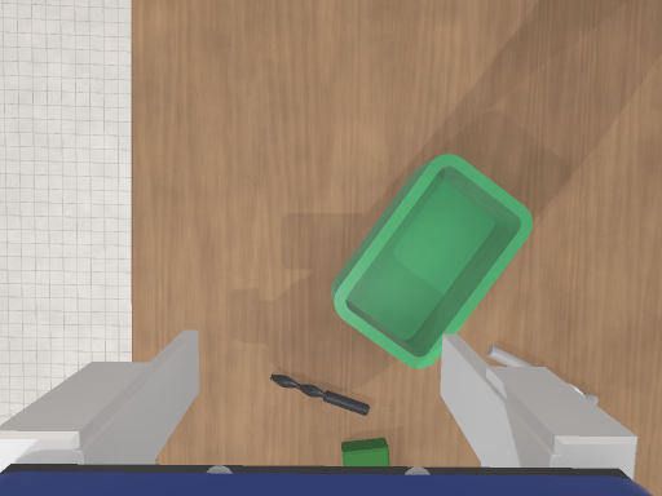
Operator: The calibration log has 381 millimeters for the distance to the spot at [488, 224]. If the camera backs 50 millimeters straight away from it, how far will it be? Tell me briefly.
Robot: That would be 431 millimeters.
